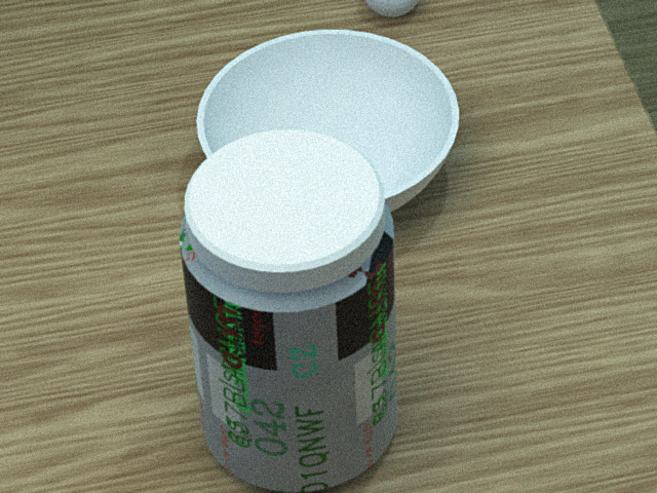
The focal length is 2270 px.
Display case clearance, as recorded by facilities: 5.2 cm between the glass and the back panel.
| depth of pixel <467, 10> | 111.2 cm. |
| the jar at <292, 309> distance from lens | 82.7 cm. |
